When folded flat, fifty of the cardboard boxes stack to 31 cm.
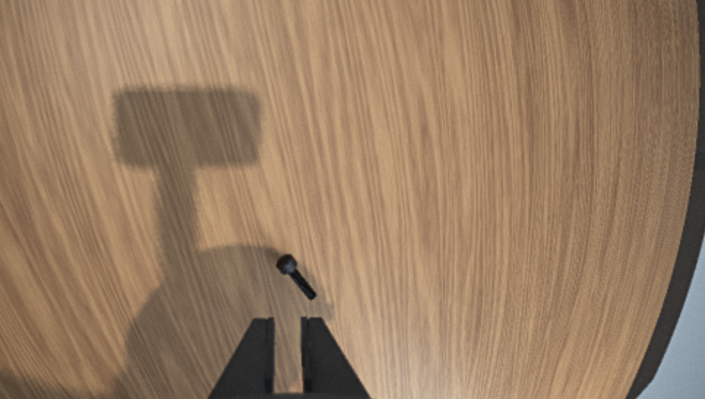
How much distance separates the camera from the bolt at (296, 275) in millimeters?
It's roughly 196 mm from the lens.
